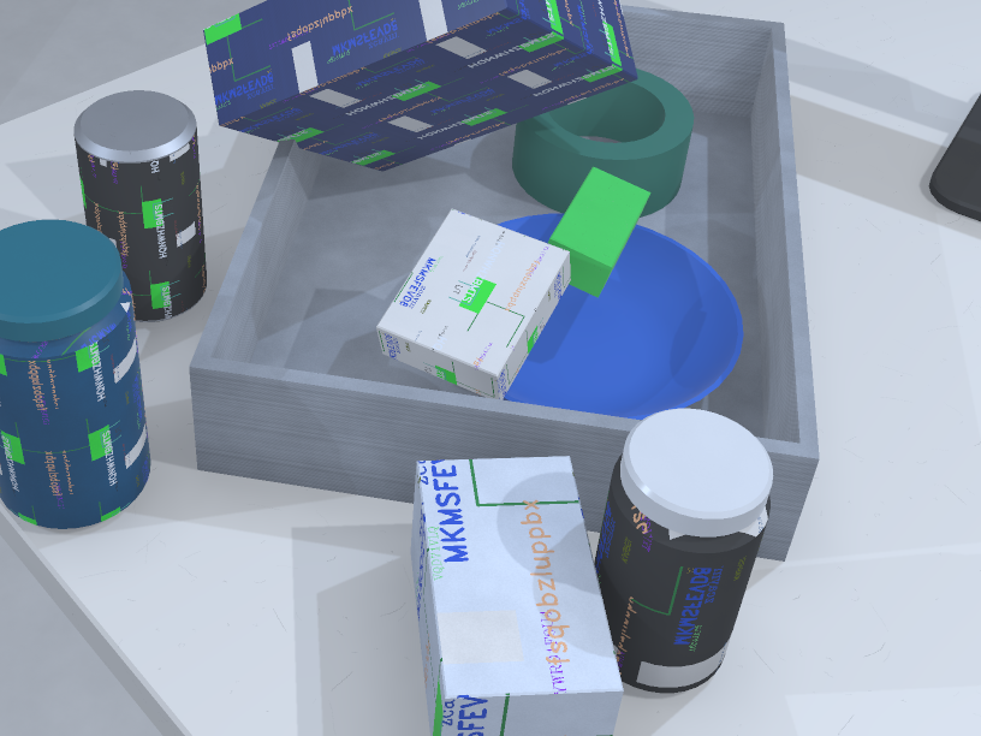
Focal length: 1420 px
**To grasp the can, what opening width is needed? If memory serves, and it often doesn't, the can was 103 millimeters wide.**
64 millimeters

